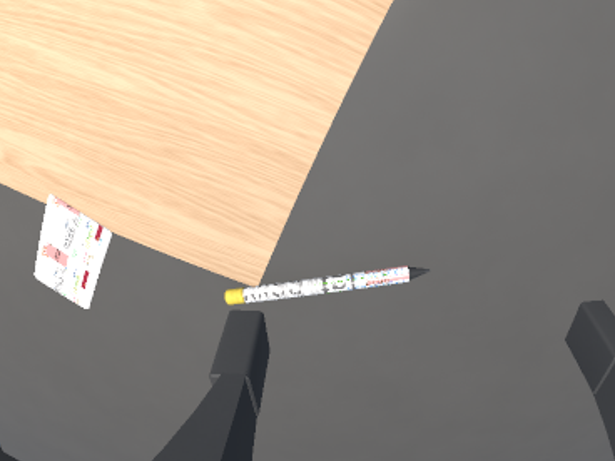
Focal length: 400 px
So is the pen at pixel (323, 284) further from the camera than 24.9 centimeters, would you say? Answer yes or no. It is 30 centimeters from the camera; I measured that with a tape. Yes
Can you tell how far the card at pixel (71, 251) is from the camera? The camera is 31.2 centimeters from the card at pixel (71, 251).
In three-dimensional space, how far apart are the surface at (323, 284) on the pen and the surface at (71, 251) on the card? I get 22.4 centimeters.
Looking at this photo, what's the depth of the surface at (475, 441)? 43.7 centimeters from the camera.
